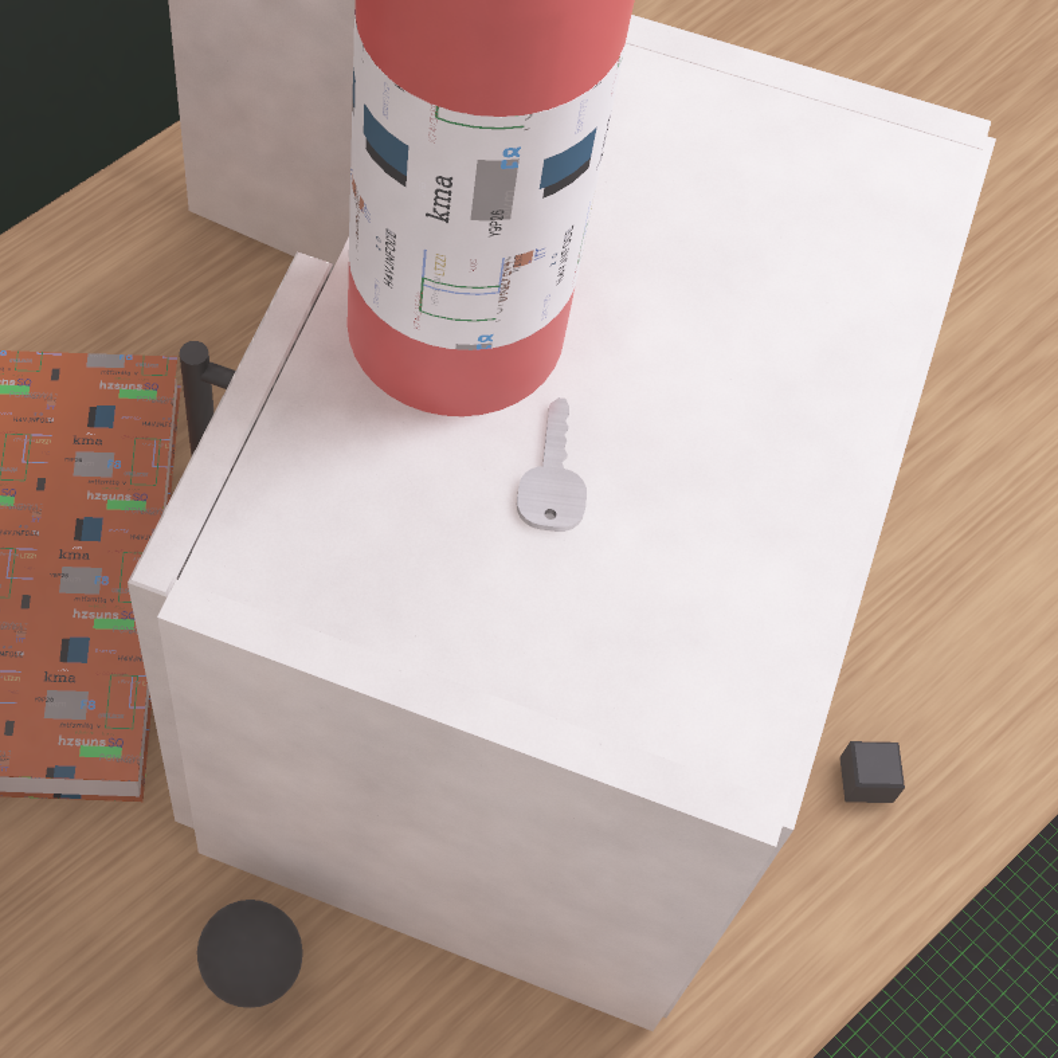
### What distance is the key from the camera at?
60.7 cm.

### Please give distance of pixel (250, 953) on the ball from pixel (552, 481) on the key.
24.1 cm.

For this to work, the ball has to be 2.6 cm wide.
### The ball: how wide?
4.1 cm.

